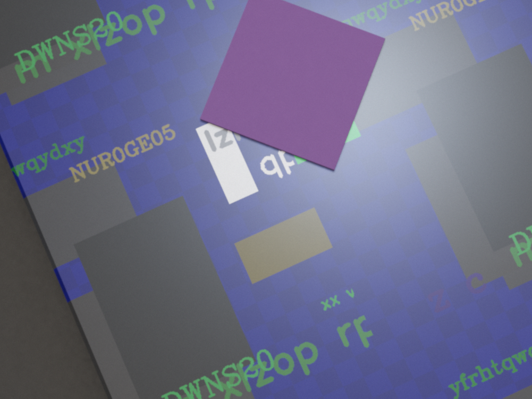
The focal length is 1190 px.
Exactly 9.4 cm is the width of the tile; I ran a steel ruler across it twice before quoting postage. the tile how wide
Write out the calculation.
True size ~ 9.4 cm (given)
There's nothing to calculate: the width is 9.4 cm.
